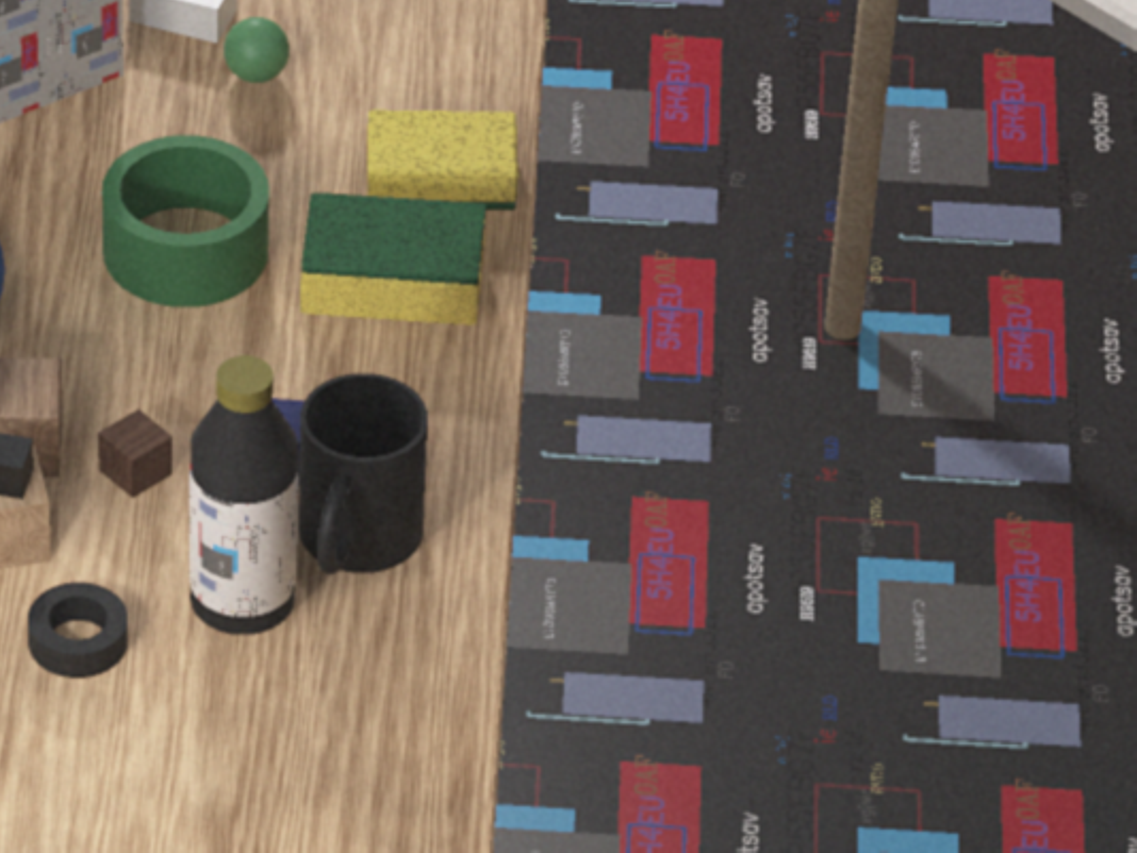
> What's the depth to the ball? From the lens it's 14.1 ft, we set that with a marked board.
14.1 ft
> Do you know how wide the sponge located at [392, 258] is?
0.3 ft
